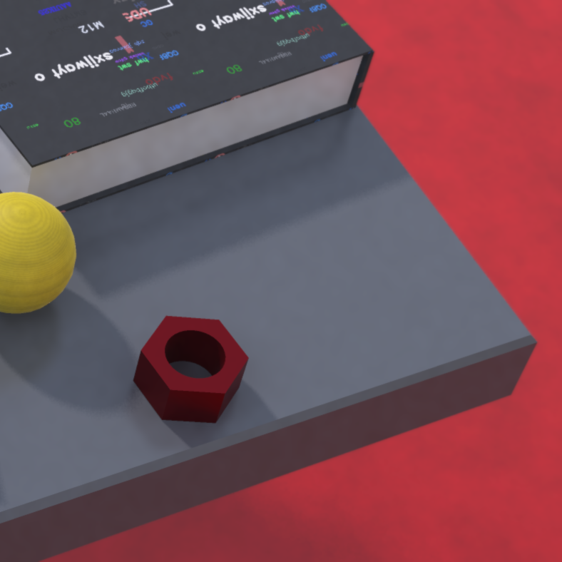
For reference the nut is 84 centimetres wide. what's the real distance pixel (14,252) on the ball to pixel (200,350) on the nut roughly 5.9 centimetres
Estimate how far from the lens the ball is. roughly 49.1 centimetres
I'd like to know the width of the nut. 84 centimetres can't be right. It looks like about 2.7 centimetres.
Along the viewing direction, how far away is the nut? roughly 51.4 centimetres
